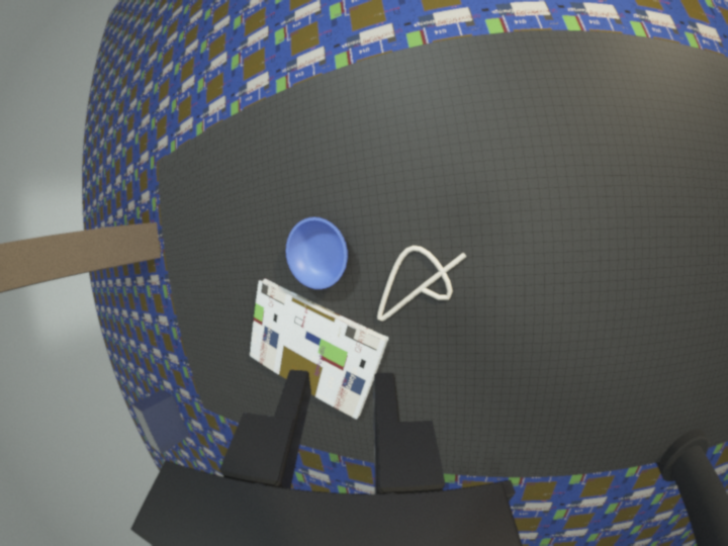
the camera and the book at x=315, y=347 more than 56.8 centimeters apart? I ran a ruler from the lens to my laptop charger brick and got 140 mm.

No.

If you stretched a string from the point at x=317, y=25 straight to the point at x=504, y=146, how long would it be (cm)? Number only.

131.7

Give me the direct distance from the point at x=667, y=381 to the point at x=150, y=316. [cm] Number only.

282.4

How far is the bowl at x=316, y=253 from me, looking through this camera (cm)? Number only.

36

